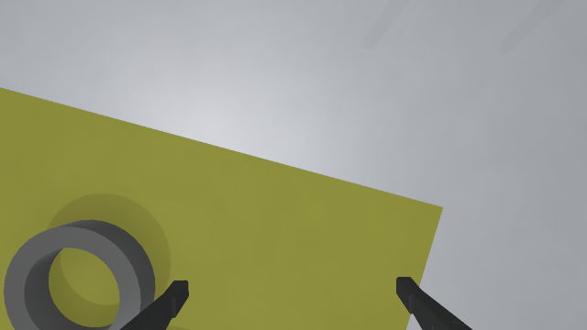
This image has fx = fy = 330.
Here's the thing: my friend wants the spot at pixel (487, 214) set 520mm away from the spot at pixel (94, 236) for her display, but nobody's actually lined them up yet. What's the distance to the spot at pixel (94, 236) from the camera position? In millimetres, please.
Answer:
Around 251mm.
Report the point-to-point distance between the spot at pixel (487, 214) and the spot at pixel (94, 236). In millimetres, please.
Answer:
Around 304mm.
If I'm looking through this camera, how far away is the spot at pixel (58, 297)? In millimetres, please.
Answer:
Around 280mm.
